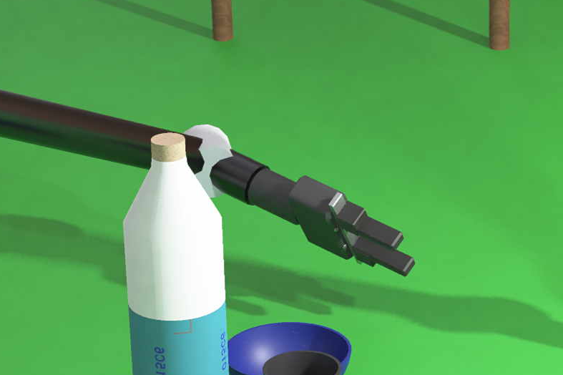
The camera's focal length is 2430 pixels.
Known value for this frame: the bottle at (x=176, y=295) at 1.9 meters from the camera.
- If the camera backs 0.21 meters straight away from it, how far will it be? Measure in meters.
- That comes to 2.11 meters.
